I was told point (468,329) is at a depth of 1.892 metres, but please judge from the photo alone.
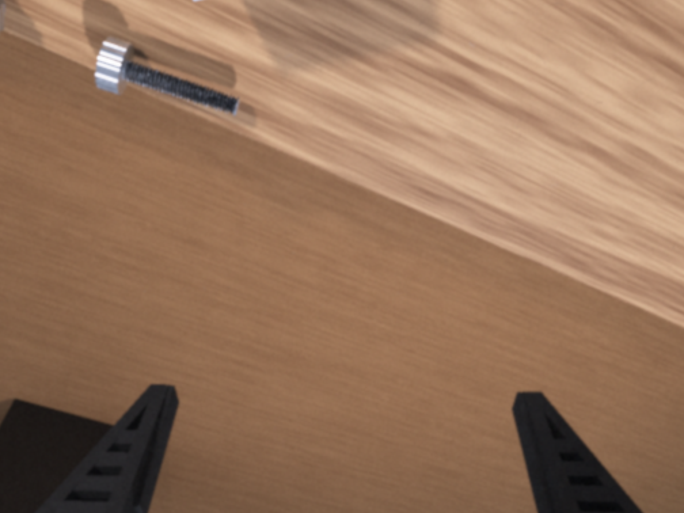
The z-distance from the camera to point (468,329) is 1.437 metres.
